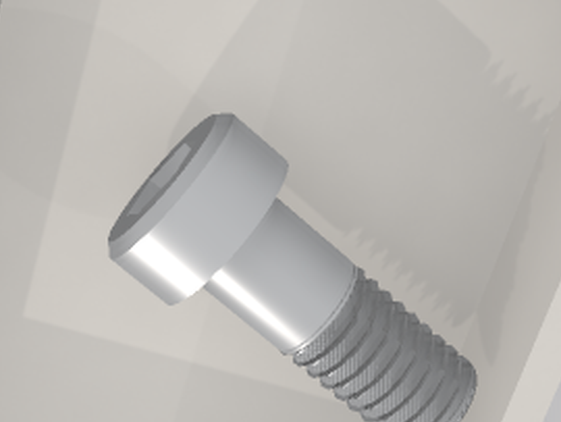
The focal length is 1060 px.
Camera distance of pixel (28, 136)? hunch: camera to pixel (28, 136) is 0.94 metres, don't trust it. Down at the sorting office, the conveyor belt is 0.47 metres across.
Pixel (28, 136) sits about 0.15 metres away.

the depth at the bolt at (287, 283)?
The depth is 0.136 metres.

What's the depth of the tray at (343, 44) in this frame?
The camera is 0.145 metres from the tray at (343, 44).

